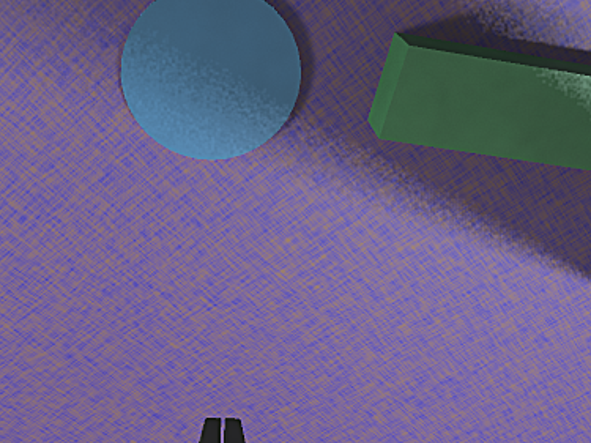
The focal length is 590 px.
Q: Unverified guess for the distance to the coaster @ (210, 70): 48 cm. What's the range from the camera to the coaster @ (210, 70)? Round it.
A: 31 cm
